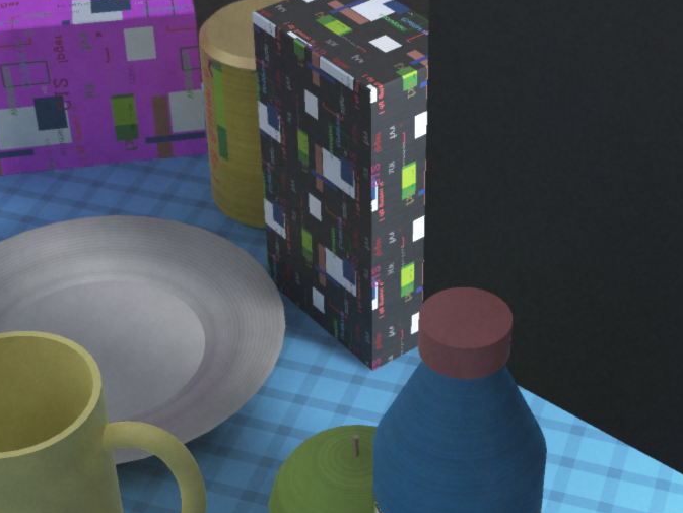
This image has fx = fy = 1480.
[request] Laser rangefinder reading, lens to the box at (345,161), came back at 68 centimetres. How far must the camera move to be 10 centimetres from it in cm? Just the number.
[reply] 58
